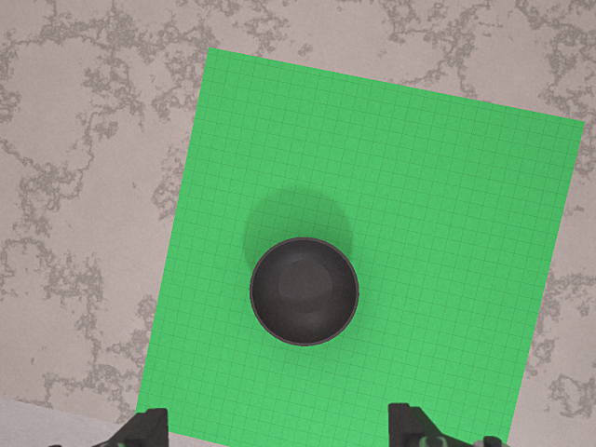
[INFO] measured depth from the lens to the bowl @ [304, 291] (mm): 458
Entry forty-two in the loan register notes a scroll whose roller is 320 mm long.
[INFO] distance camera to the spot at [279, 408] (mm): 468
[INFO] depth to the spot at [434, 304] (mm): 454
